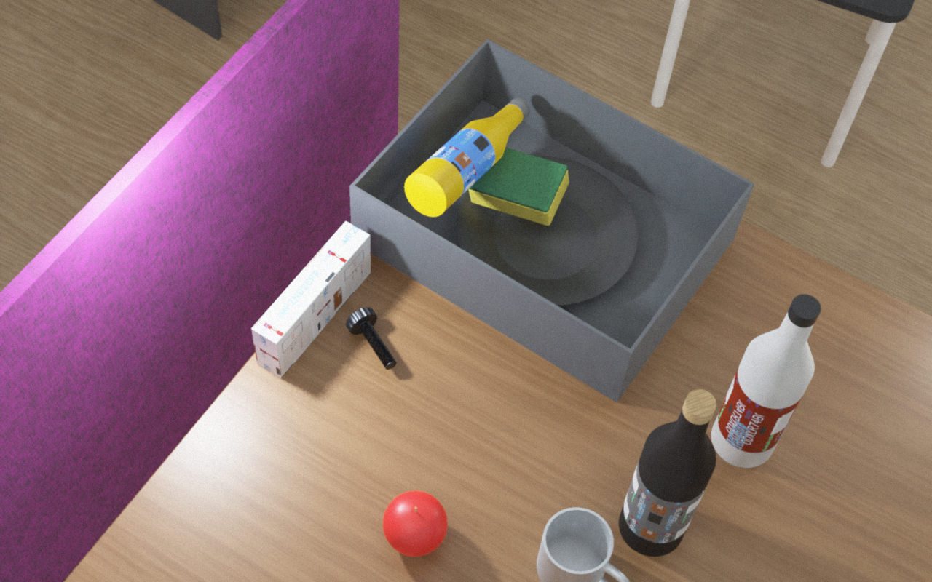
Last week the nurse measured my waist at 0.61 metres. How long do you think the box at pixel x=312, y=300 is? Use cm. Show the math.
Distance from the camera ≈ 169.0 cm
Edges: (258, 363), (367, 233)
Apparent size = sqrt((367 - 258)^2 + (363 - 233)^2) = 170 px
Focal length ≈ 1400 px
Real size = distance from the camera * apparent size / focal length = 169.0 * 170 / 1400 = 20.5 cm
